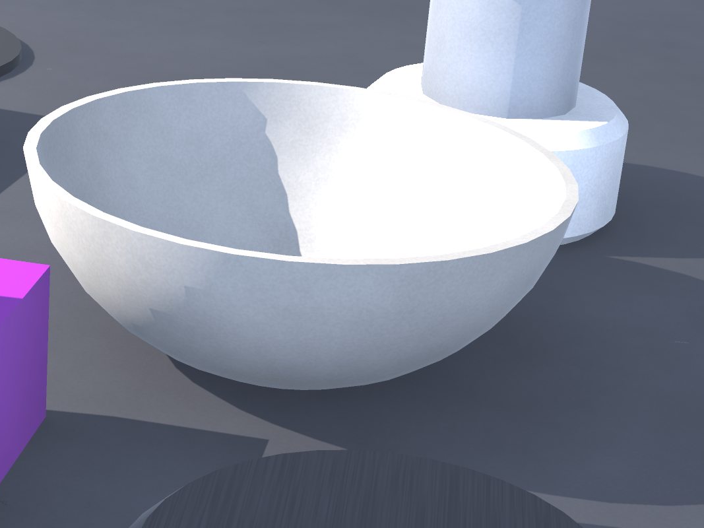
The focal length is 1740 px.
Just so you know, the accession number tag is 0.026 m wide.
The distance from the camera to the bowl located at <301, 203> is 0.471 m.
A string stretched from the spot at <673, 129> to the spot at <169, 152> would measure 0.236 m.
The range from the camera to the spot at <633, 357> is 0.44 m.
